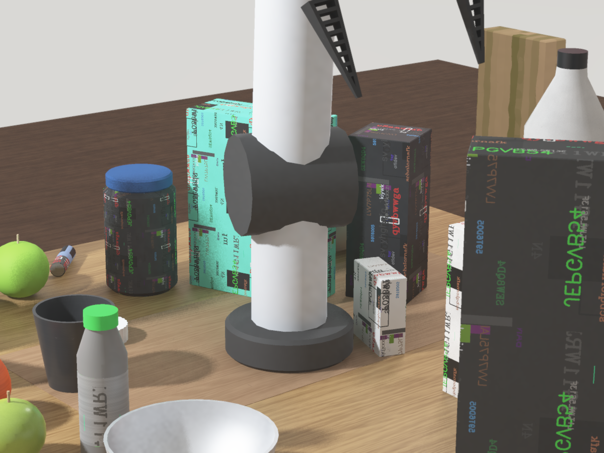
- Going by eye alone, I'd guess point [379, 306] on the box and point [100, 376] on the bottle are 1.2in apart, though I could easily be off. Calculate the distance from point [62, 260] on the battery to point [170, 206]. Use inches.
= 6.7
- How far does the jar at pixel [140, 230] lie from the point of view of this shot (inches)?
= 66.5
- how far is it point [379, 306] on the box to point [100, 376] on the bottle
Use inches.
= 13.8
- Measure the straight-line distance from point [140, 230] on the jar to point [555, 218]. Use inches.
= 26.1
